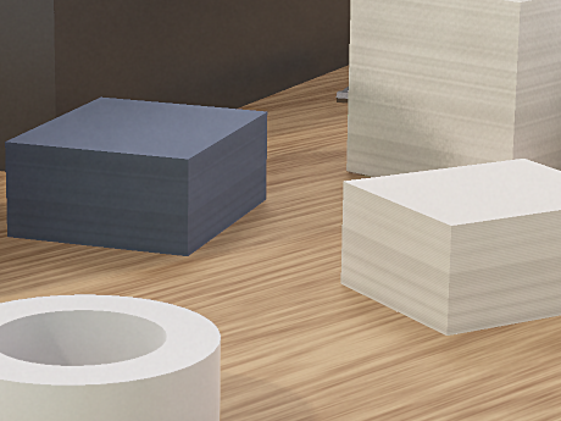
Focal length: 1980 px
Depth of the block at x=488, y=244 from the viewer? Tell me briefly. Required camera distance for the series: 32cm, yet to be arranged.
The depth is 42.4cm.
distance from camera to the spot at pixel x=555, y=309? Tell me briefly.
Maybe 43.8cm.
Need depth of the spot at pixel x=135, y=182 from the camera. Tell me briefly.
About 48cm.
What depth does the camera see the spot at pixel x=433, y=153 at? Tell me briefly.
The spot at pixel x=433, y=153 sits about 54.4cm away.
